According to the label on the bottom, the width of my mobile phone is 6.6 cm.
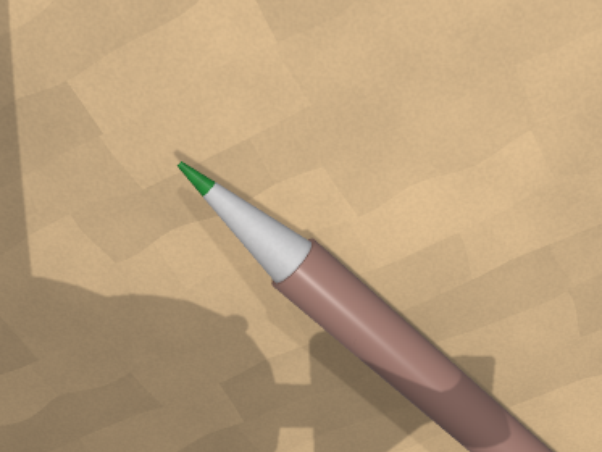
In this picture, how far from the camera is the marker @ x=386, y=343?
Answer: 15.9 cm from the camera.
